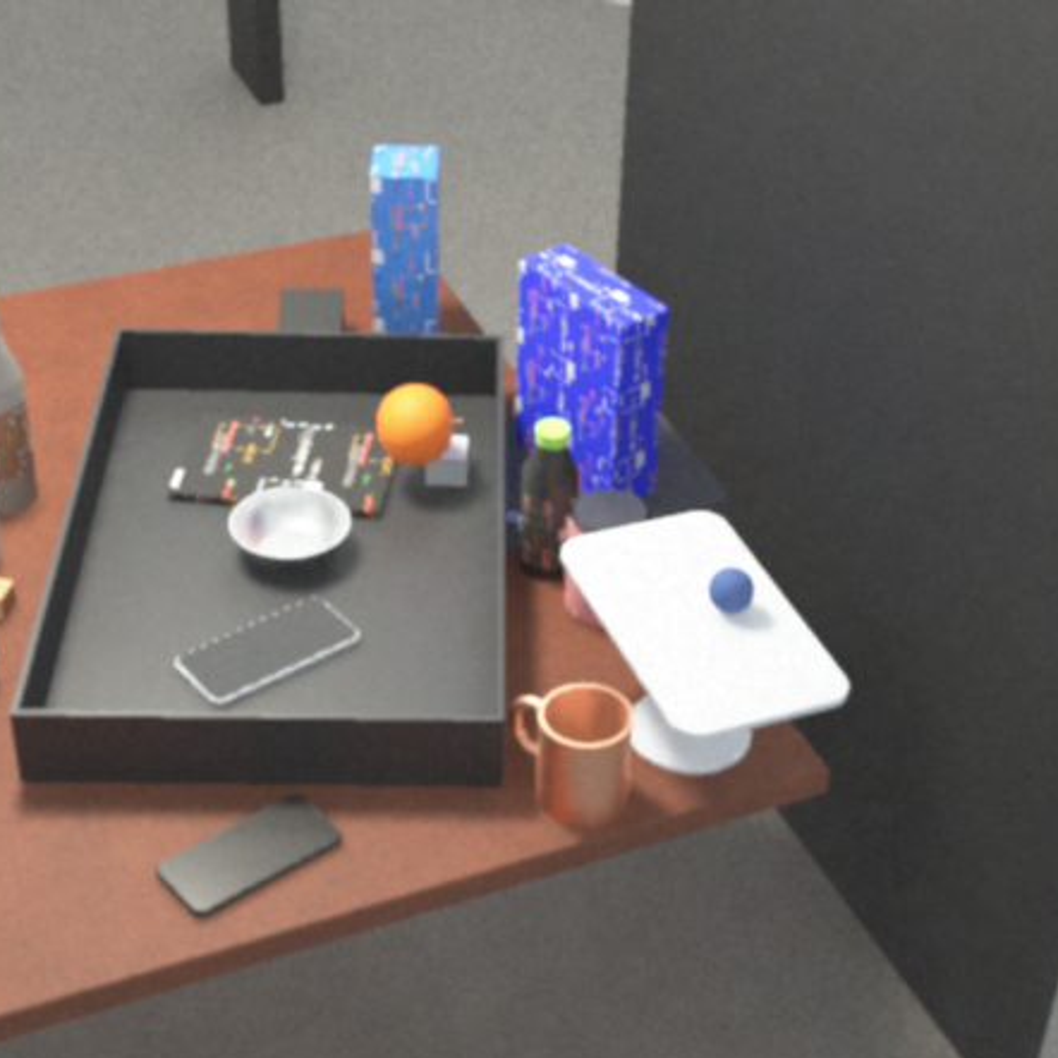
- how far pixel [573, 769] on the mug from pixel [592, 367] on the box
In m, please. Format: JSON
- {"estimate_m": 0.48}
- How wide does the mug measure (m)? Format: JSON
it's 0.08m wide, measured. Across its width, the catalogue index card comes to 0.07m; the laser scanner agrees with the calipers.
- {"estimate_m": 0.08}
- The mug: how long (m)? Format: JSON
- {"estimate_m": 0.12}
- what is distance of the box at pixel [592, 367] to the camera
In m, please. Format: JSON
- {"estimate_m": 2.06}
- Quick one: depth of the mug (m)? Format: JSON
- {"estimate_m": 1.74}
